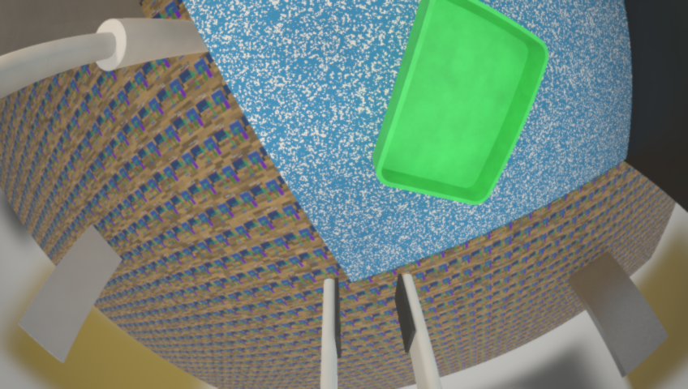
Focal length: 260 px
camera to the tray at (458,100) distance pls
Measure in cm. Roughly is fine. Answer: 35
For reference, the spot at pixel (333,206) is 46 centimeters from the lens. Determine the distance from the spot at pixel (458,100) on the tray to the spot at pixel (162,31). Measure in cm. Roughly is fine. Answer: 55
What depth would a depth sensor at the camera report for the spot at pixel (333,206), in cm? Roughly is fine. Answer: 46
